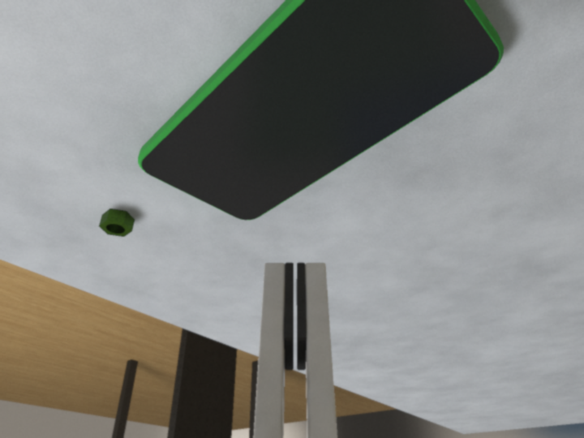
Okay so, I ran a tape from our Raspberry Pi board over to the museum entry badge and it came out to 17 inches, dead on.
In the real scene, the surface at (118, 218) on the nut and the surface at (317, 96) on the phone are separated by 6 inches, point to point.
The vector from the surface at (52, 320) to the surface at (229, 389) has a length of 41 inches.
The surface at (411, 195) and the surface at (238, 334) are 10 inches apart.
